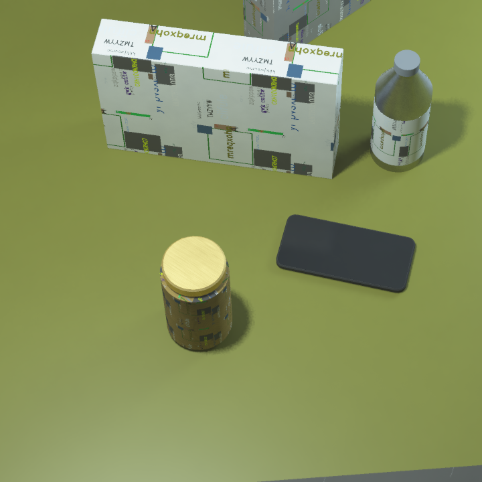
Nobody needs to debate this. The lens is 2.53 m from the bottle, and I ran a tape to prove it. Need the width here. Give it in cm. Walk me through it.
Depth = 253.0 cm (from the question)
Edge pixels: (373, 107), (429, 114)
Size in pixels = √((429 - 373)² + (114 - 107)²) = 56 px
Focal length ≈ 1510 px
Physical size = depth · size in pixels / focal length = 253.0 · 56 / 1510 = 9.4 cm
